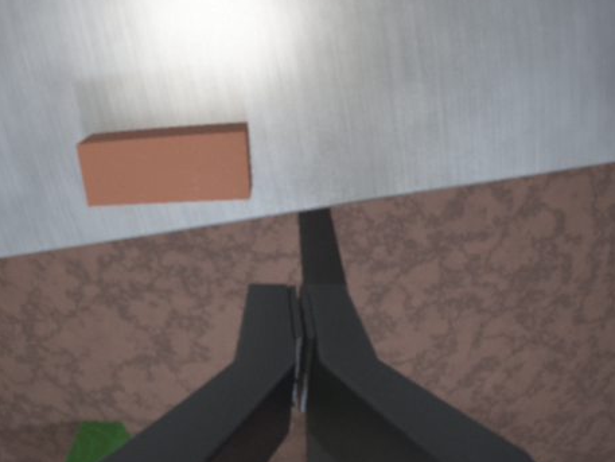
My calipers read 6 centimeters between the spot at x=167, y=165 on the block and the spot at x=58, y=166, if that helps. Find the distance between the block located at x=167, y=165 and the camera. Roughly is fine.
17 centimeters
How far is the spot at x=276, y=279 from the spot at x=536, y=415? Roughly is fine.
114 centimeters
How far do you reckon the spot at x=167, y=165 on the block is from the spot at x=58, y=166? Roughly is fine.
6 centimeters
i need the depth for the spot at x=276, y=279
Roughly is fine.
116 centimeters
